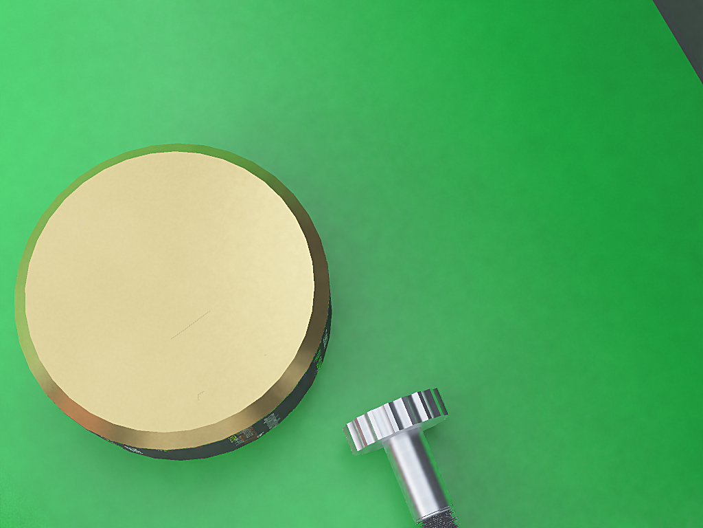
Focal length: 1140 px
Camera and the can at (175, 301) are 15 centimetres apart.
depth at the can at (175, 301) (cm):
15
